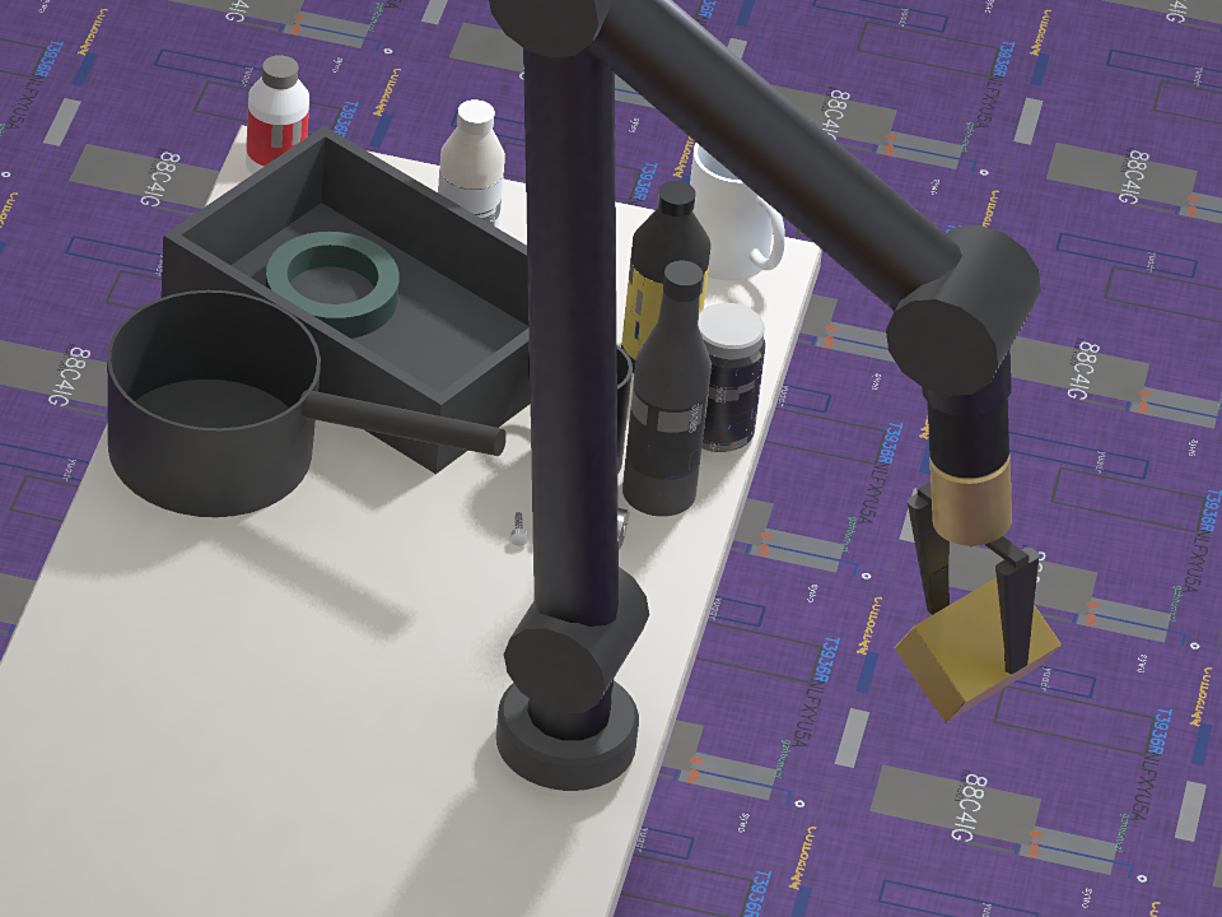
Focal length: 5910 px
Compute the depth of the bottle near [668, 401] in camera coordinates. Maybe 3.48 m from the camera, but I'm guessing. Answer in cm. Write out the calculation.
Actual span ≈ 5.9 cm
Edges: (633, 384), (707, 392)
Span in the image = sqrt((707 - 633)^2 + (392 - 384)^2) = 74 px
Depth = focal length * actual span / span in the image = 5910 * 5.9 / 74 = 471.2 cm
